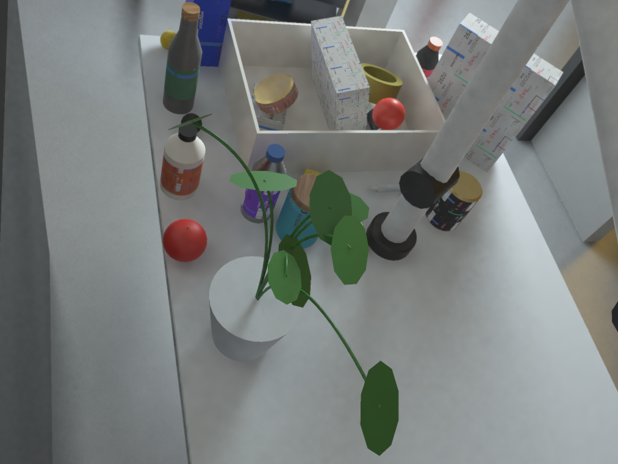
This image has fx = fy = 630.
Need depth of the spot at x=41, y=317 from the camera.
around 1.485m

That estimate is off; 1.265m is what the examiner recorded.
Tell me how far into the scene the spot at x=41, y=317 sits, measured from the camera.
1.265m

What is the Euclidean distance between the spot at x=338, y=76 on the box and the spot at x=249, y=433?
around 0.558m

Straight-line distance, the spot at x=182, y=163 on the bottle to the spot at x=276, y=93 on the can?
around 0.23m

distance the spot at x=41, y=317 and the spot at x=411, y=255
around 0.752m

